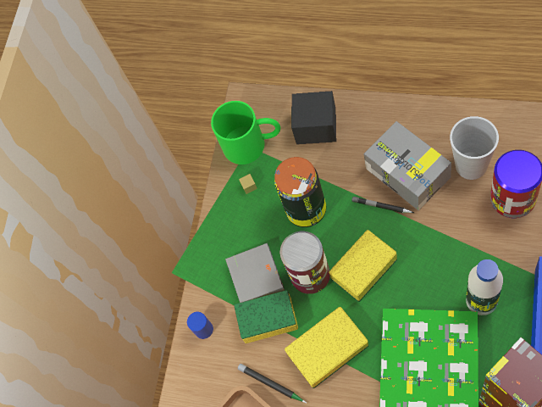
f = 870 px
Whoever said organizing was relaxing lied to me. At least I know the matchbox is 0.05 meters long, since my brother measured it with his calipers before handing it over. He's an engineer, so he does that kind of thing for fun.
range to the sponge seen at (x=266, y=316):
1.4 meters
